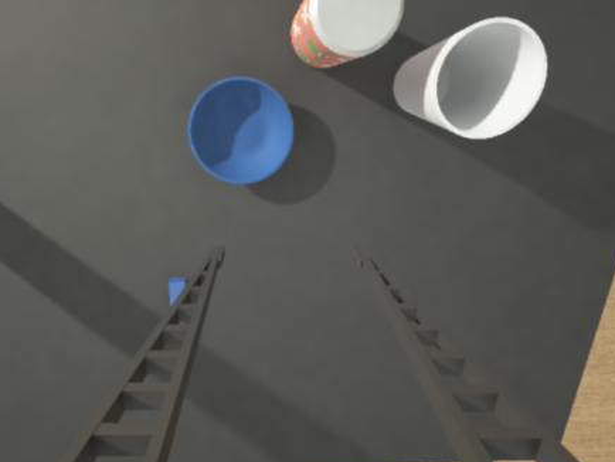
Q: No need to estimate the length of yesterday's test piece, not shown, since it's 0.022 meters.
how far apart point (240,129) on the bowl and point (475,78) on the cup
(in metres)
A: 0.236 meters
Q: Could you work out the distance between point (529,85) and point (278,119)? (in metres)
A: 0.215 meters
